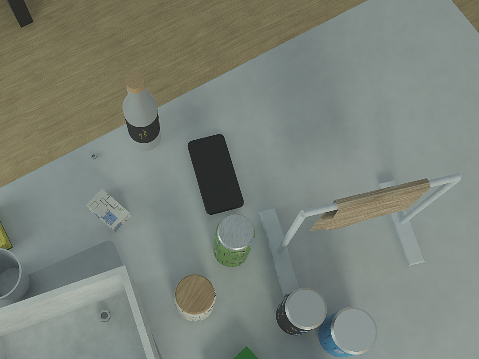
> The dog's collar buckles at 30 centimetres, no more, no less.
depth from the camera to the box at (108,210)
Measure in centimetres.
Approx. 110.6 centimetres
